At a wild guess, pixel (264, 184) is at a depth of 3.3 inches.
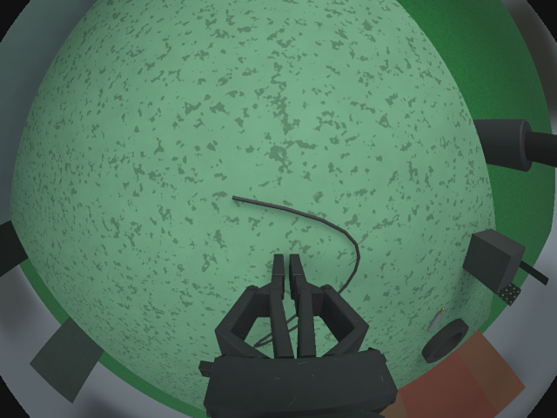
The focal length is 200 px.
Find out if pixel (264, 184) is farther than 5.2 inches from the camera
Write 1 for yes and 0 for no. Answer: 1
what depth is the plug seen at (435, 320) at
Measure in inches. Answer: 8.6
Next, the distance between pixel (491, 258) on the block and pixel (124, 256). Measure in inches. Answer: 17.5
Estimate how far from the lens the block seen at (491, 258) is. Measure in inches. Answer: 5.8
